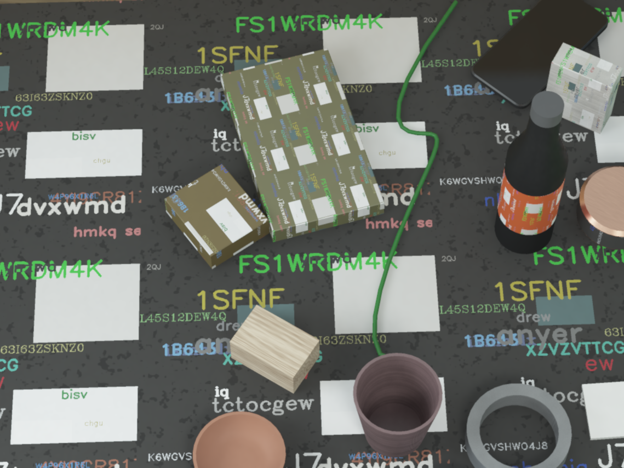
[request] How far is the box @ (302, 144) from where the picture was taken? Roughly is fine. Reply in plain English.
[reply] Roughly 6 feet from the viewpoint.
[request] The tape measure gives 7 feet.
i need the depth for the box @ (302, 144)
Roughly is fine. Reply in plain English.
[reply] The stated value is 7 feet.
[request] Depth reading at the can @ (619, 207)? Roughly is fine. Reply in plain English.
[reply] The depth is 7 feet.
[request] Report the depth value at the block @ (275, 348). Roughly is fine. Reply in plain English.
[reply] It's 7 feet away.
